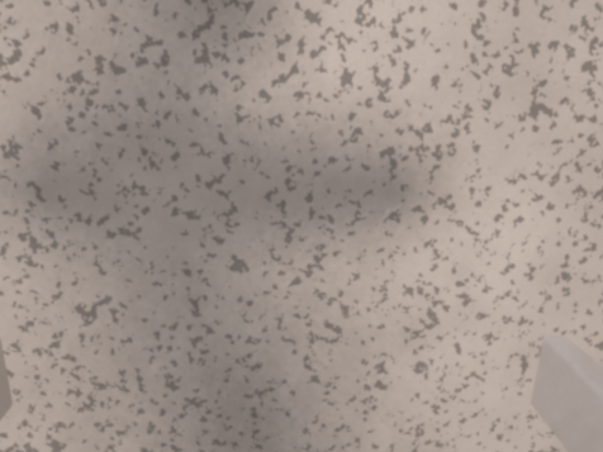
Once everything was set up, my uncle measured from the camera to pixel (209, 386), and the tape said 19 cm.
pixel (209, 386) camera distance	19 cm
